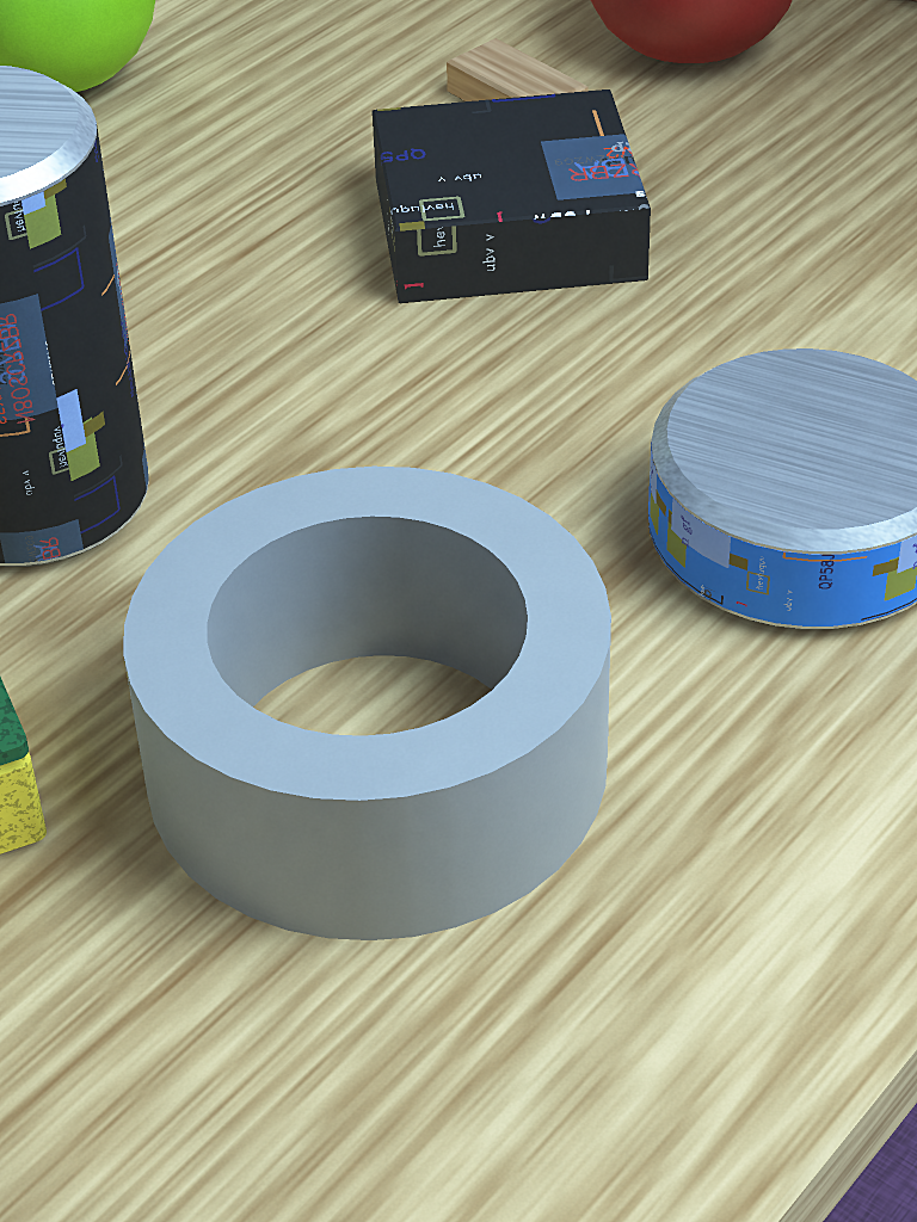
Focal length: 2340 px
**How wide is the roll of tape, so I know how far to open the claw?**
111 millimetres.

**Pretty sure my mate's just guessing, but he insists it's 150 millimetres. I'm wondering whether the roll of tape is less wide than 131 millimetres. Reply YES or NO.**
YES.

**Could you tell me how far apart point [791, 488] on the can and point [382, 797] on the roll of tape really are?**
157 millimetres.

